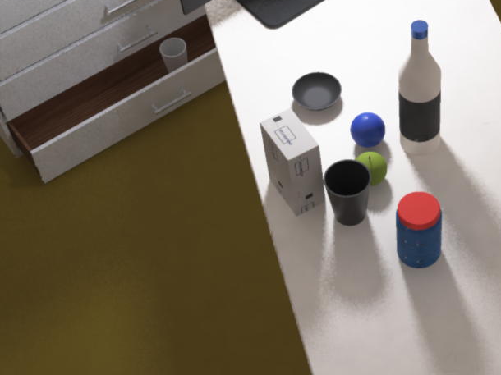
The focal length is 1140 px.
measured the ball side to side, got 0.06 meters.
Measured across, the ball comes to 0.06 meters.
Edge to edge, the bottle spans 0.07 meters.
